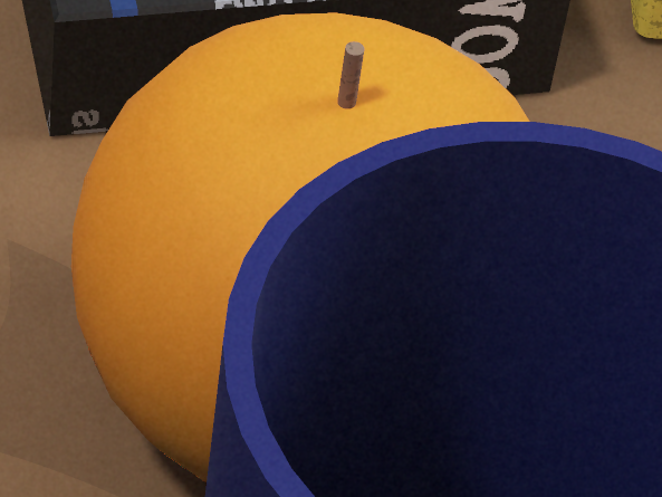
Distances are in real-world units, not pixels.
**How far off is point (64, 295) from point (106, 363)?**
48 mm

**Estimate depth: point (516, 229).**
346 mm

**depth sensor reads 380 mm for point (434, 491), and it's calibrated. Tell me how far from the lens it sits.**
380 mm

